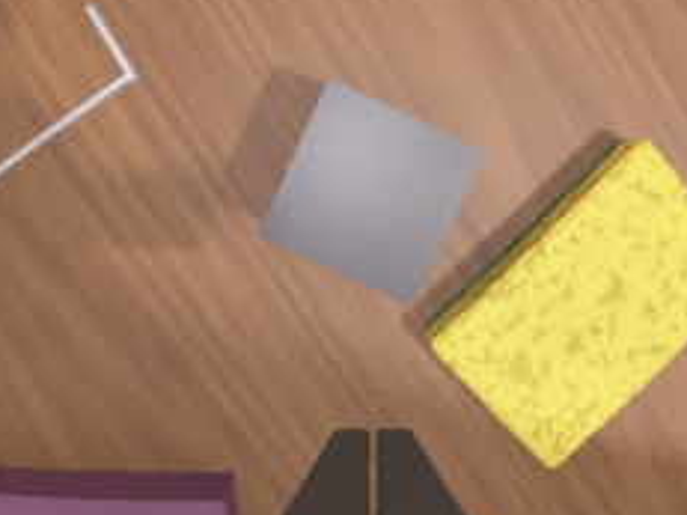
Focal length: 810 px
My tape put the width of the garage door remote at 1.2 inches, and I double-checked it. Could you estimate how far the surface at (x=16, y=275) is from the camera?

11 inches

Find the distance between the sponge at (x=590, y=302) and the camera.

10 inches

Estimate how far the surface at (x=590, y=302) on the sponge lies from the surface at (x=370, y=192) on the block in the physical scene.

3 inches

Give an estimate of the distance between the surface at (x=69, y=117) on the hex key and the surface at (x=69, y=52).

1 inch

